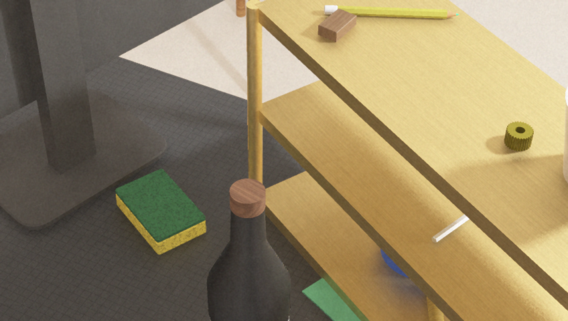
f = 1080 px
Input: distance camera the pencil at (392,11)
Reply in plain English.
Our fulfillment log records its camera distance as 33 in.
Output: Relative to the camera, the pencil at (392,11) sits at a depth of 33 in.
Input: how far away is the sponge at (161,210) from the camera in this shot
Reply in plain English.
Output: The sponge at (161,210) is at a depth of 38.1 in.
